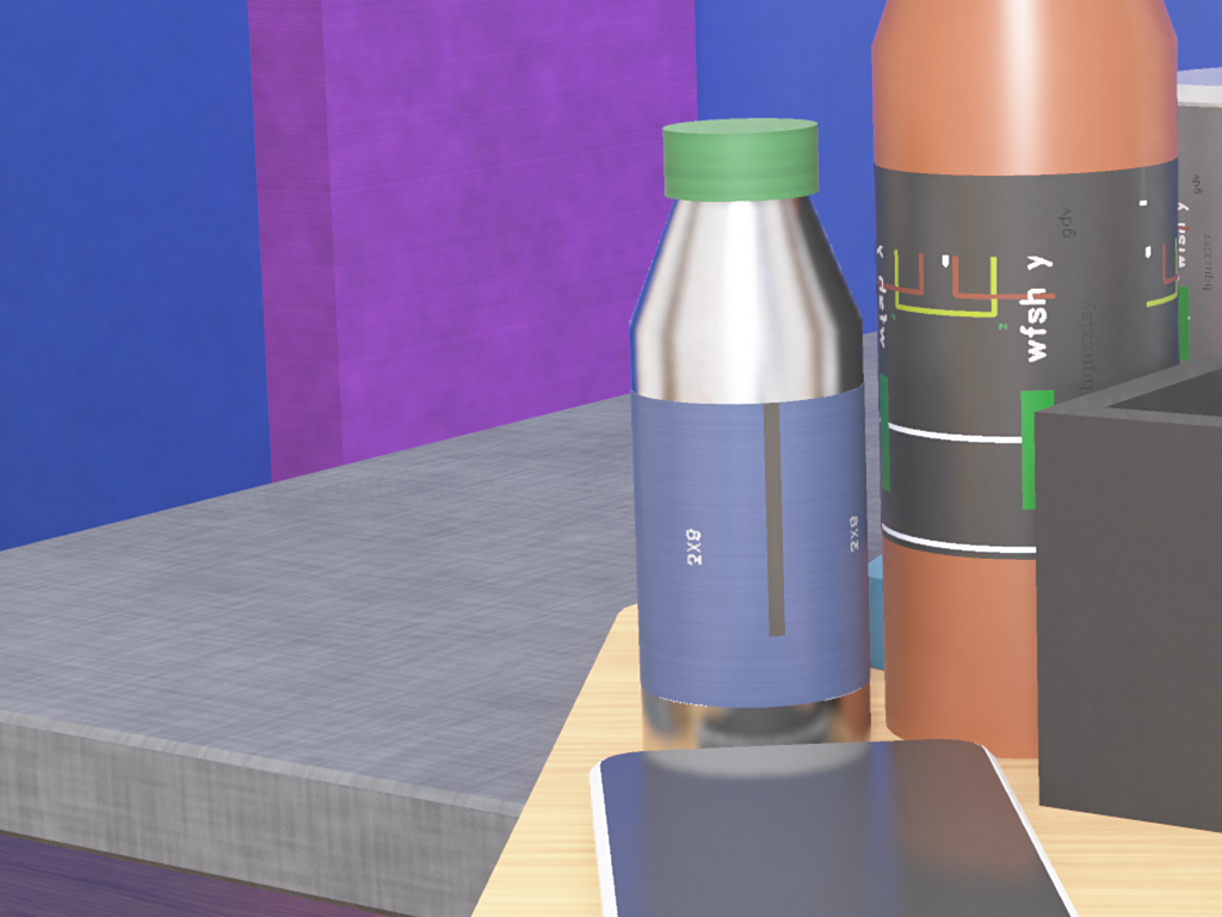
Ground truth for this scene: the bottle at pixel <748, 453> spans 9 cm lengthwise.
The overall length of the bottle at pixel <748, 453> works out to 9 cm.
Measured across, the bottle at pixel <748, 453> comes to 3 cm.
